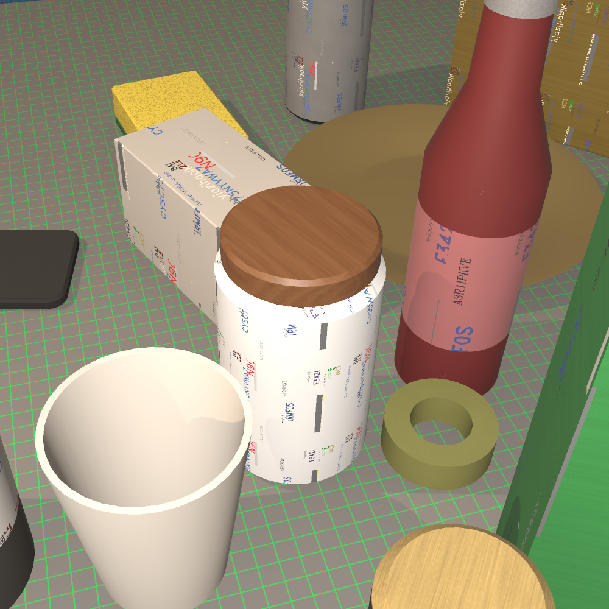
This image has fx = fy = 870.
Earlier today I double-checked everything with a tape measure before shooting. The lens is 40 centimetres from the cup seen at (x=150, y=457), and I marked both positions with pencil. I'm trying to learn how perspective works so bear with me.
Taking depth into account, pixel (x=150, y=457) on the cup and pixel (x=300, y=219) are 13.1 centimetres apart.
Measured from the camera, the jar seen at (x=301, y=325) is 35.6 centimetres away.
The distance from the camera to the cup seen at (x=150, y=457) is 40 centimetres.
